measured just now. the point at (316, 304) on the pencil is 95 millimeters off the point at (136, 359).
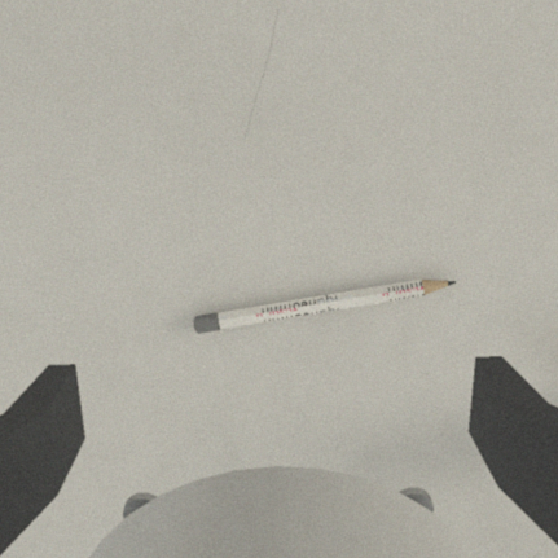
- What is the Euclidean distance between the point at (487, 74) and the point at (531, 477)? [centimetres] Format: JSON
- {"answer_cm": 17.5}
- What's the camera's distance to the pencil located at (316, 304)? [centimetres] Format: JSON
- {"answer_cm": 28.2}
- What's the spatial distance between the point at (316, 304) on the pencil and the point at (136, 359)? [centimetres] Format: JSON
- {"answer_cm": 9.5}
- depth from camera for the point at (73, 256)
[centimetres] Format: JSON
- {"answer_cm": 28.3}
